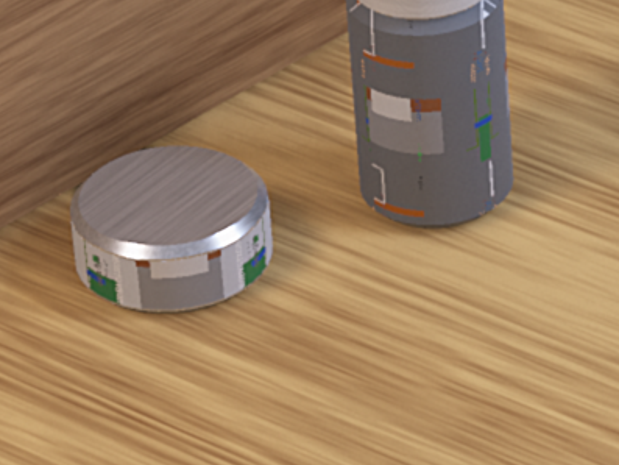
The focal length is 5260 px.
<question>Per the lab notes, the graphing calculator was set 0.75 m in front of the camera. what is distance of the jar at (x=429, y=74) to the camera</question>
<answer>About 2.23 m.</answer>
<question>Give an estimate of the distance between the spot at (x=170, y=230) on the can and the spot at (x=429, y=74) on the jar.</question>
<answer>About 0.13 m.</answer>
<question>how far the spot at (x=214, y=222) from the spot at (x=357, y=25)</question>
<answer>About 0.1 m.</answer>
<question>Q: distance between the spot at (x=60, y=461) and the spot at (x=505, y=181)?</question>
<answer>About 0.25 m.</answer>
